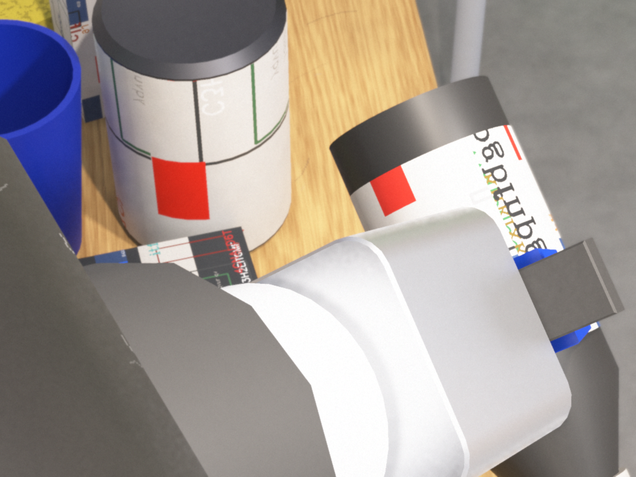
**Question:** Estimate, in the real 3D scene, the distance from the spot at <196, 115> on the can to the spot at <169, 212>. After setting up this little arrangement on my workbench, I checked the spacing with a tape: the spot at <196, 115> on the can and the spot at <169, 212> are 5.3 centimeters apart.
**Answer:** 5.3 centimeters

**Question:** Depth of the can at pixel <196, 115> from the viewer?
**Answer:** 55.1 centimeters

